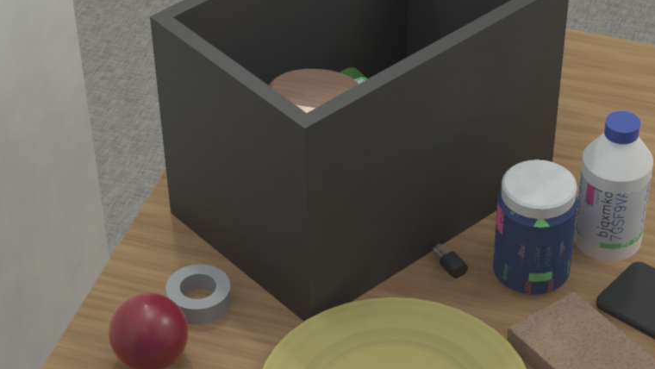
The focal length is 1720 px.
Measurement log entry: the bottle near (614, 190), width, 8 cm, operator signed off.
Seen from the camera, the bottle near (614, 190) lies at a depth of 200 cm.
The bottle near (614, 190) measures 8 cm across.
